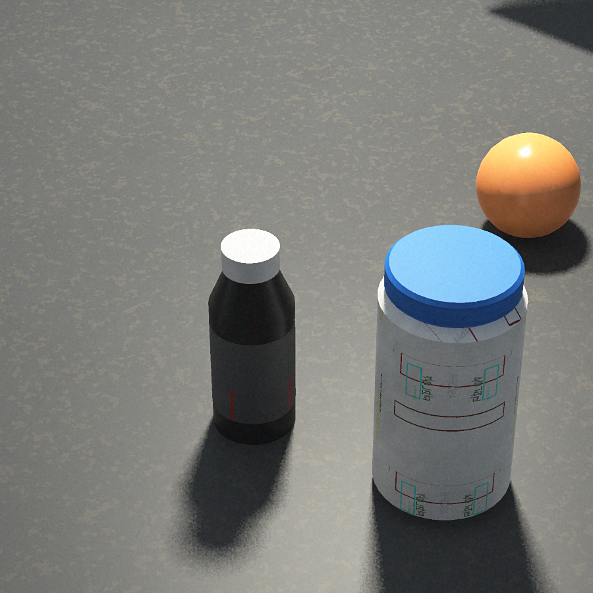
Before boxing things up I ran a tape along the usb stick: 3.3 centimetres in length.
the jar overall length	15.1 centimetres
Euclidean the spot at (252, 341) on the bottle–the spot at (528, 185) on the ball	24.1 centimetres
